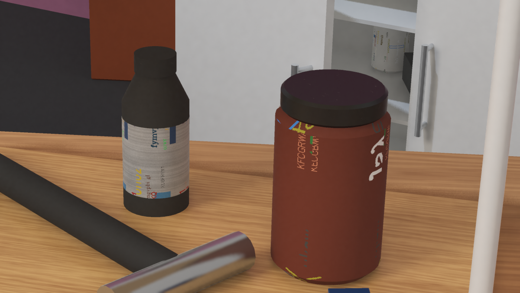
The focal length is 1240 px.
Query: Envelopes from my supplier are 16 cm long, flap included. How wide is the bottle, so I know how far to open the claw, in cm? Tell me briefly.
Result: Around 4.8 cm across.
